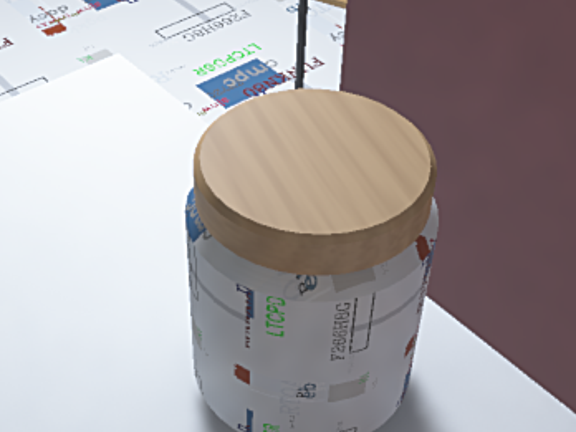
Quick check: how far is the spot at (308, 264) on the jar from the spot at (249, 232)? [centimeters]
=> 1.7
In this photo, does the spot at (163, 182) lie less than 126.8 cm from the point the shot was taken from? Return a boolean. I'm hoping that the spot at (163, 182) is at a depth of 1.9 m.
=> true
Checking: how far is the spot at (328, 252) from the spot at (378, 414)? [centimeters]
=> 7.9
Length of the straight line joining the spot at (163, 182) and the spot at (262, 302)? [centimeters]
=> 15.5
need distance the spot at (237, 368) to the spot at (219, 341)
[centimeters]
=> 1
